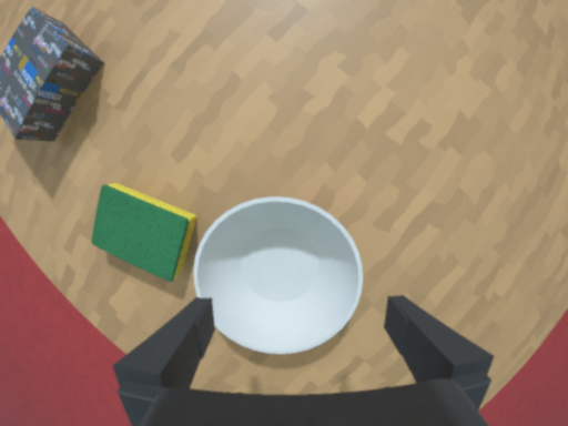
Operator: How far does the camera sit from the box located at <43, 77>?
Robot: 16.8 cm
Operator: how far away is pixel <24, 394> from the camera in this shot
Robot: 119 cm
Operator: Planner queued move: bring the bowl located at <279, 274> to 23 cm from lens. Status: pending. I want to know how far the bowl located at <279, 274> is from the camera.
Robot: 23.9 cm
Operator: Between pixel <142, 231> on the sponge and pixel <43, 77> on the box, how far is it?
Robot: 16.5 cm
